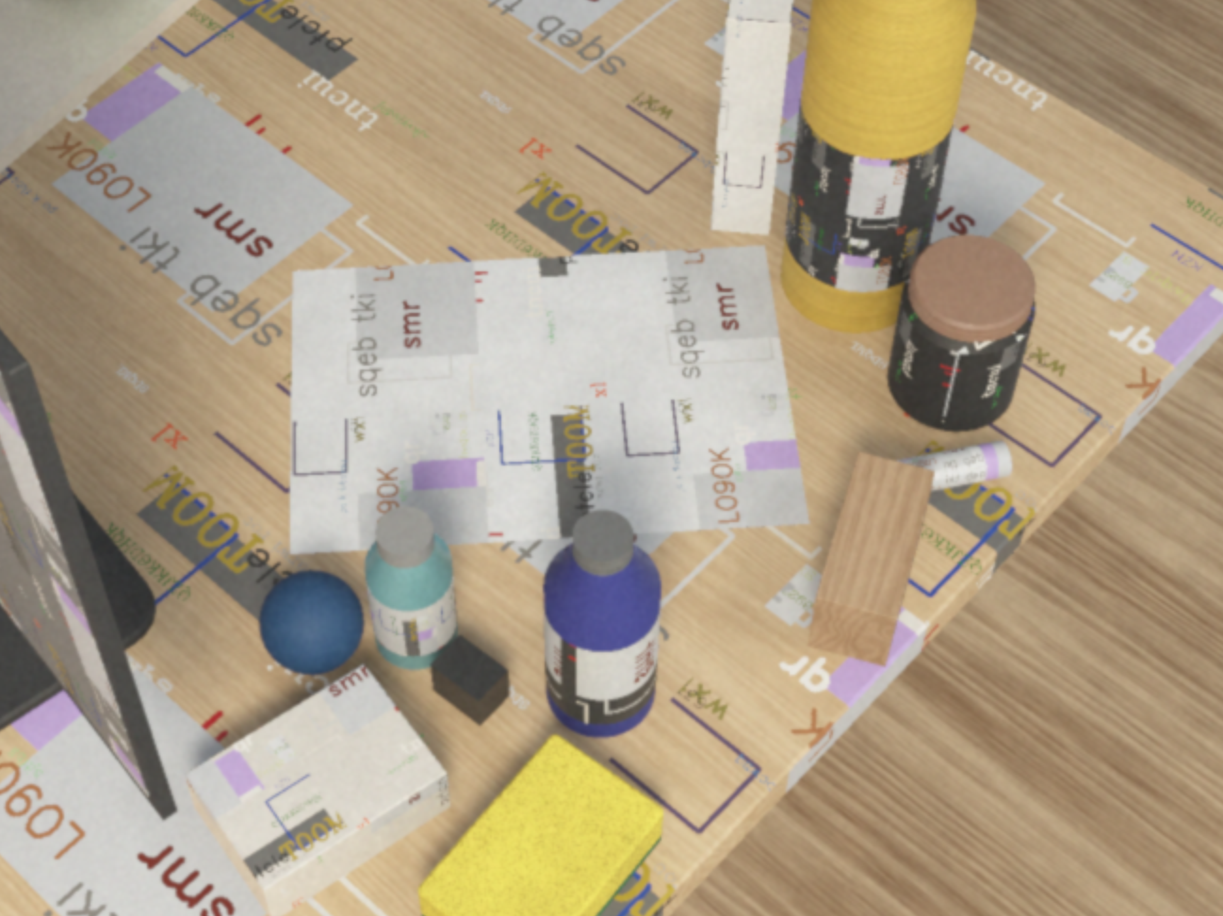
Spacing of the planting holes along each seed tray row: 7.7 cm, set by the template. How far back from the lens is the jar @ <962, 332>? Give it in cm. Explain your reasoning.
Actual span ≈ 11.6 cm
Edges: (936, 429), (984, 237)
Span in pixels = √((984 − 936)² + (429 − 237)²) = 198 px
Focal length ≈ 2170 px
Depth = focal length × actual span ÷ span in pixels = 2170 × 11.6 ÷ 198 = 127.1 cm
